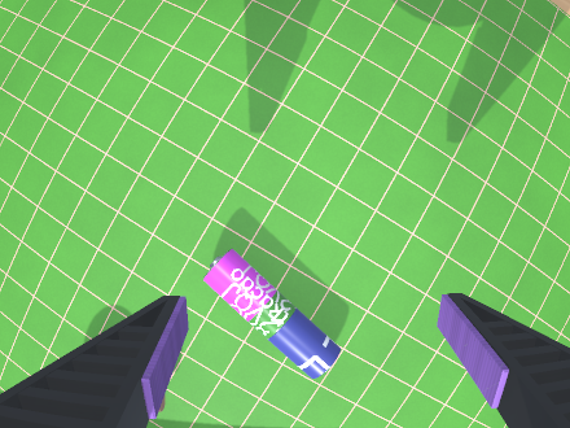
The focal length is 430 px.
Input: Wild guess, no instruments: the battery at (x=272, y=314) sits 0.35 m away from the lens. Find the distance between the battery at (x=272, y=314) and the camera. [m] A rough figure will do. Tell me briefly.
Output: Depth: 0.13 m.
